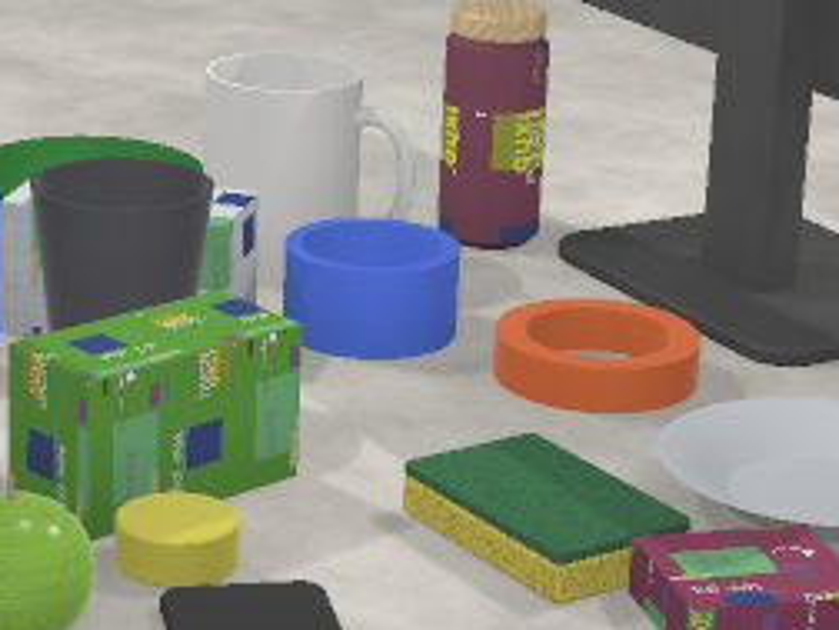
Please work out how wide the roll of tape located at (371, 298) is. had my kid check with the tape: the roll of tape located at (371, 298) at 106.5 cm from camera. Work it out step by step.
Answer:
Distance = 106.5 cm (from the question)
Opposite edges: (284, 288), (457, 288)
Size in pixels = 457 - 284 = 173 px
Focal length ≈ 2760 px
True size = distance × size in pixels / focal length = 106.5 × 173 / 2760 = 6.7 cm
